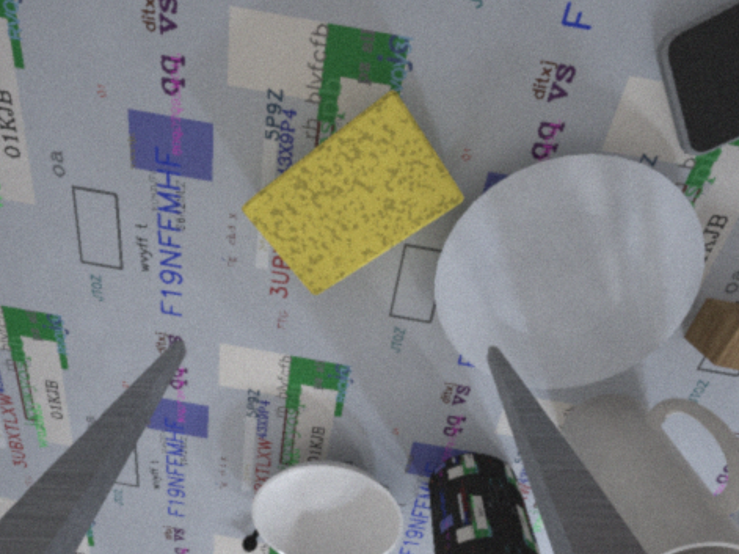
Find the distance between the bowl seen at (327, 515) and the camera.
397 mm.
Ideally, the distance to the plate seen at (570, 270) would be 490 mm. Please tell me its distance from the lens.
286 mm.
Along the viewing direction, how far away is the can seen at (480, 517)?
306 mm.
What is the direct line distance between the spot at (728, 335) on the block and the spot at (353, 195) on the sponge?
245 mm.
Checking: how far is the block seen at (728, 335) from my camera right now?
272 mm.
